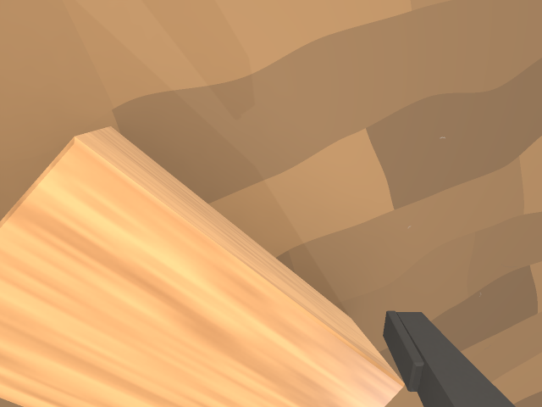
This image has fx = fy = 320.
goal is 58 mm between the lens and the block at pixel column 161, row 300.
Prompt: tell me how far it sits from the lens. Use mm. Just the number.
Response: 66

